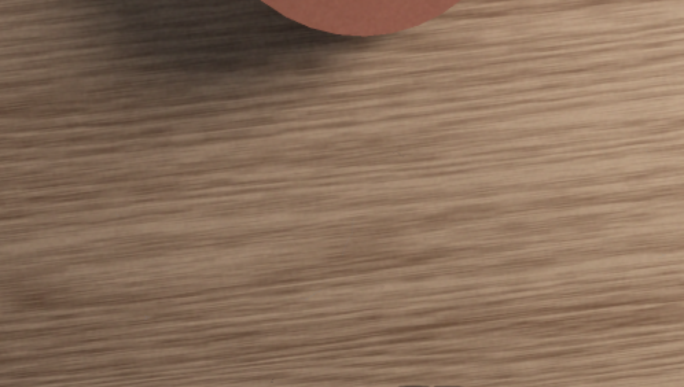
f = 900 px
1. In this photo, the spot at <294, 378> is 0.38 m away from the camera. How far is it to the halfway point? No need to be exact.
0.19 m
